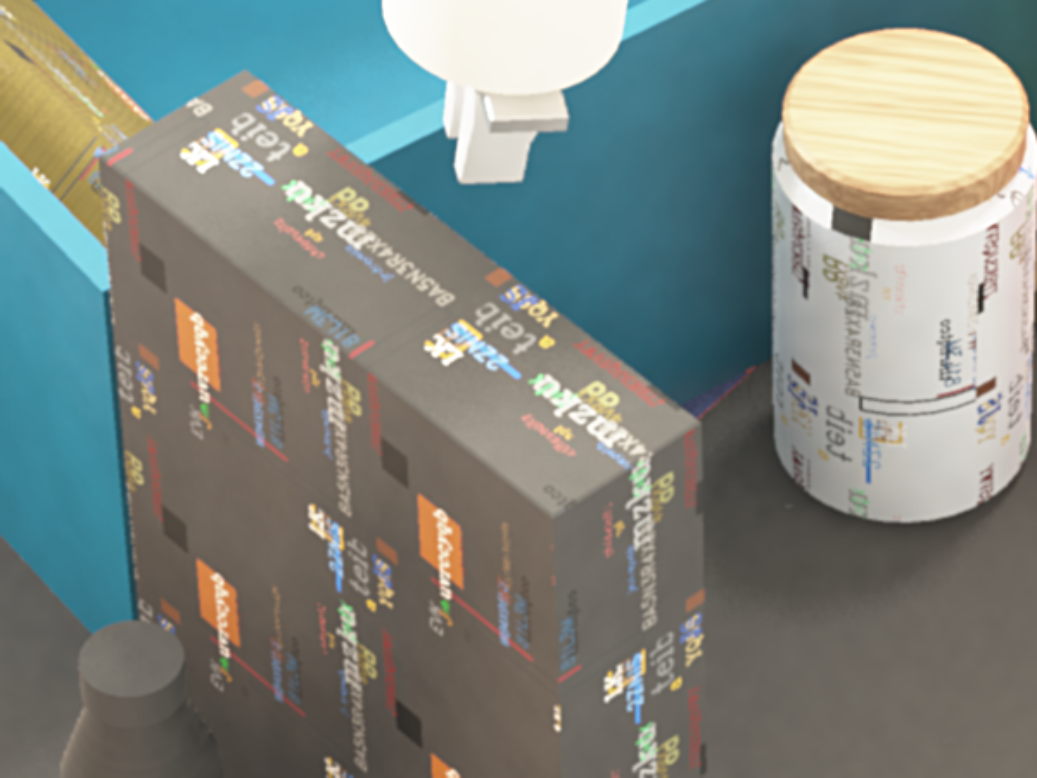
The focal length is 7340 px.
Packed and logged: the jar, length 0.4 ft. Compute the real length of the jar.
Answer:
It's 0.4 ft long.
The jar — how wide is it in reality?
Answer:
0.2 ft wide.
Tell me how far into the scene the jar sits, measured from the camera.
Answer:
That's 5.7 ft.
